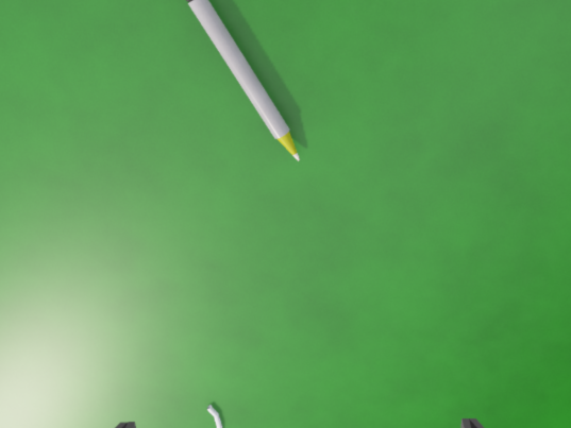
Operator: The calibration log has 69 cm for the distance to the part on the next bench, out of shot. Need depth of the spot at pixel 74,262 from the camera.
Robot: 39 cm
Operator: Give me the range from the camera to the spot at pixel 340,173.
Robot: 35 cm
